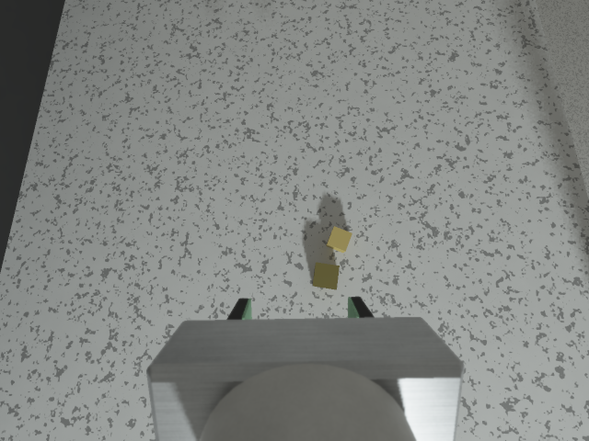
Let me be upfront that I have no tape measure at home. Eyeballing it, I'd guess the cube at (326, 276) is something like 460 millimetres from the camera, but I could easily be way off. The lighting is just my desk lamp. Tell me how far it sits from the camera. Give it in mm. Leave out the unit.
344
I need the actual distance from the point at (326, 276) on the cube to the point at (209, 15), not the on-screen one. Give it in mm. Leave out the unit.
545
